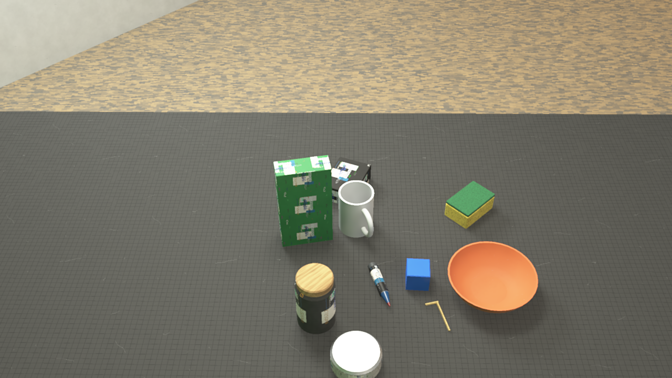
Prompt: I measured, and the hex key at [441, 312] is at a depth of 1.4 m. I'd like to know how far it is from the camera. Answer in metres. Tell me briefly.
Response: 1.4 m from the camera.

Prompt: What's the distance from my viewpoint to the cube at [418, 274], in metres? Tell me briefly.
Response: The camera is 1.42 m from the cube at [418, 274].

